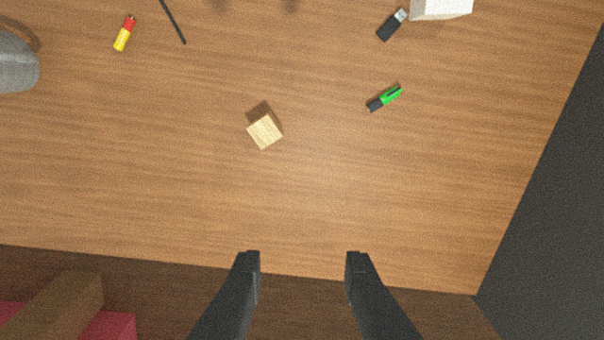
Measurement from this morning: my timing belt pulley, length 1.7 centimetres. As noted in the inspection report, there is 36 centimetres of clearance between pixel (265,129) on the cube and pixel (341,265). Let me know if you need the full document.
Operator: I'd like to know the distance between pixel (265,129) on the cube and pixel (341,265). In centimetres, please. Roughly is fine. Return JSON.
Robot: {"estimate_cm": 36}
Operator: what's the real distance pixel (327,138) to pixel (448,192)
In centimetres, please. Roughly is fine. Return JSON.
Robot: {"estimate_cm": 28}
